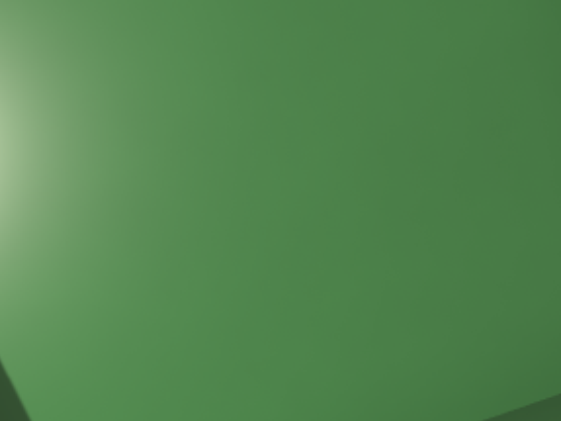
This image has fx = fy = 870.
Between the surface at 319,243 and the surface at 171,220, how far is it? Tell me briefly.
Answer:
About 5.6 cm apart.
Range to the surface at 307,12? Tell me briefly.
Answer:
I'd estimate 30.4 cm.
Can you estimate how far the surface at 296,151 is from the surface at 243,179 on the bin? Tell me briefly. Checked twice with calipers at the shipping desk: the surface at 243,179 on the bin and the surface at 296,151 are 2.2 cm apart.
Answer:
It comes to 2.2 cm.
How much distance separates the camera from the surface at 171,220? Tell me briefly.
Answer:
That's 32.6 cm.
